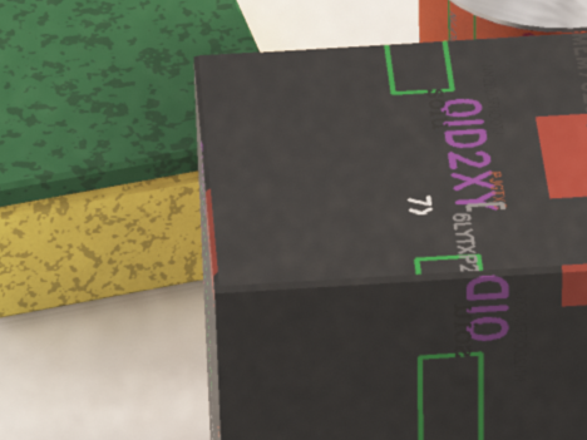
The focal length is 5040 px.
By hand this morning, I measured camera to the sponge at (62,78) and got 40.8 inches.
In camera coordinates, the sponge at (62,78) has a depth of 40.8 inches.
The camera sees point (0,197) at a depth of 39.8 inches.
